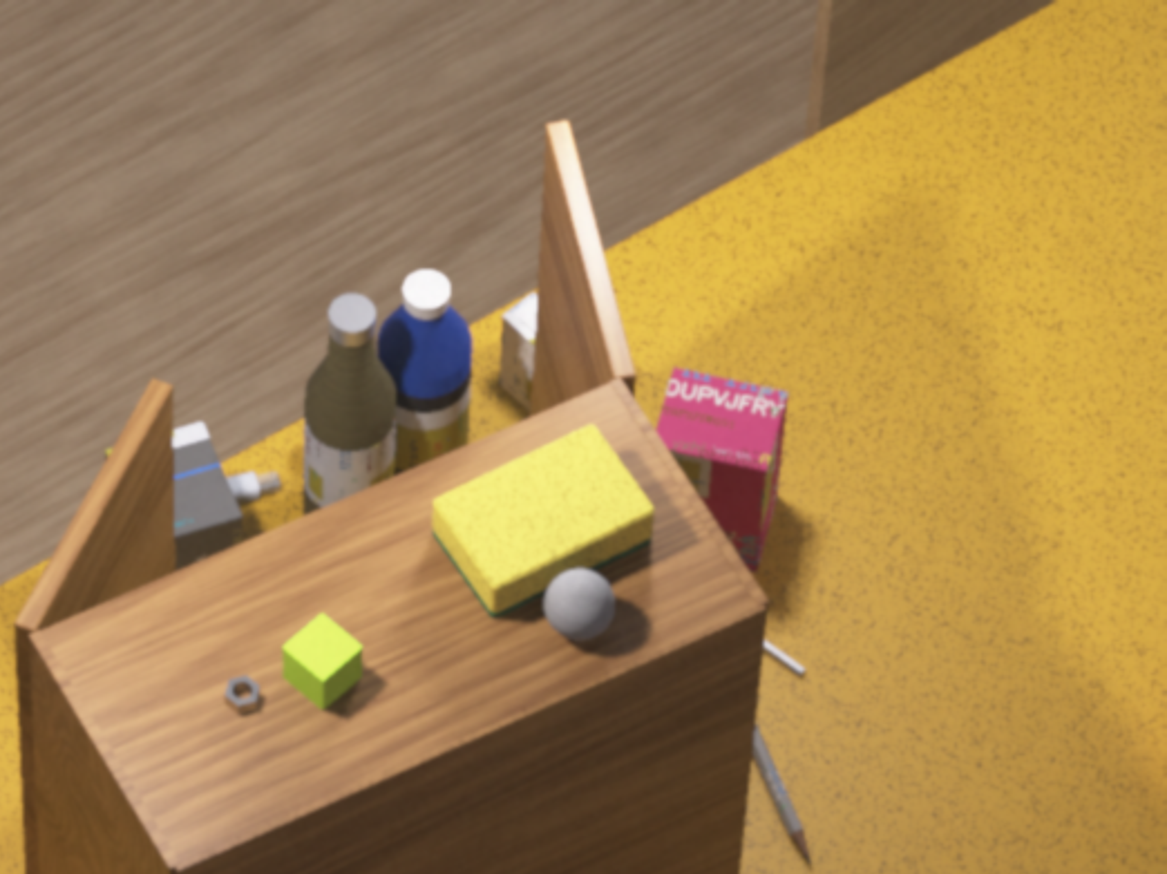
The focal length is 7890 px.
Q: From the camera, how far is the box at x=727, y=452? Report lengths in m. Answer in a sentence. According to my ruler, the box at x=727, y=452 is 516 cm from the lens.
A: The depth at the box at x=727, y=452 is 5.16 m.
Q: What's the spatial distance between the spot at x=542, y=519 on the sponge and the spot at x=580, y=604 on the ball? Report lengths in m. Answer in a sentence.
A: The straight-line distance between the spot at x=542, y=519 on the sponge and the spot at x=580, y=604 on the ball is 0.07 m.
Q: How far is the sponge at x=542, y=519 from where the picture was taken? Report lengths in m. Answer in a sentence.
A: The camera sees the sponge at x=542, y=519 at a depth of 4.78 m.
